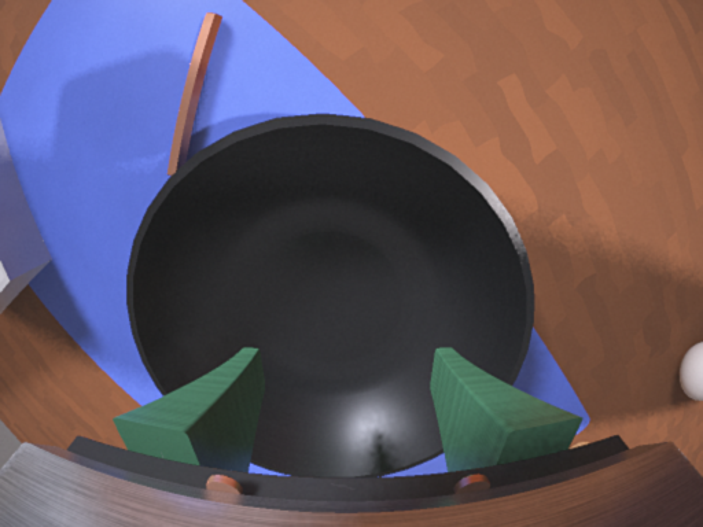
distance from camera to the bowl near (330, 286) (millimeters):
138
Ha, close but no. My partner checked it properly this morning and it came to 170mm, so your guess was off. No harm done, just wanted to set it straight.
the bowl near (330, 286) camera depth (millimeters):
170
